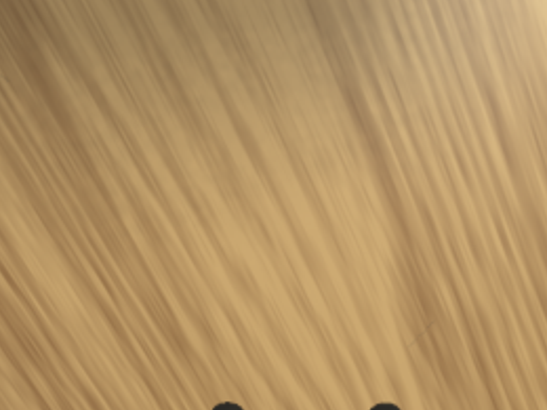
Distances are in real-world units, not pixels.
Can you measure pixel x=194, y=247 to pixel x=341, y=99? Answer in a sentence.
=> The vector from pixel x=194, y=247 to pixel x=341, y=99 has a length of 0.06 m.
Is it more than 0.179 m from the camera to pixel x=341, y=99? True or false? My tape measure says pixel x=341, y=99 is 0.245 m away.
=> true
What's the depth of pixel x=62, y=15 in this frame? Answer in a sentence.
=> Pixel x=62, y=15 is at a depth of 0.241 m.
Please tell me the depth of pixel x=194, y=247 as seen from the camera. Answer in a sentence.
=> Along the camera's viewing axis, pixel x=194, y=247 is 0.27 m out.
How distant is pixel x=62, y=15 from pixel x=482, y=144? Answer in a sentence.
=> A straight line from pixel x=482, y=144 to pixel x=62, y=15 would be 0.111 m long.
